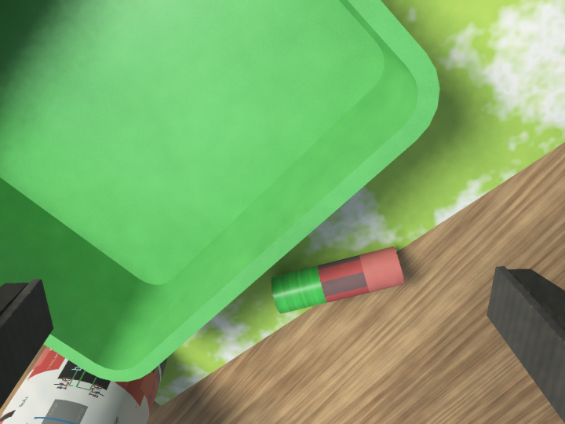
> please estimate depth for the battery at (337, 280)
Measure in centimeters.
25.3
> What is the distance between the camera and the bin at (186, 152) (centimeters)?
24
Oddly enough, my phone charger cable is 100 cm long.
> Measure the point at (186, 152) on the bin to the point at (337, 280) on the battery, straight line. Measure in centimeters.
10.3
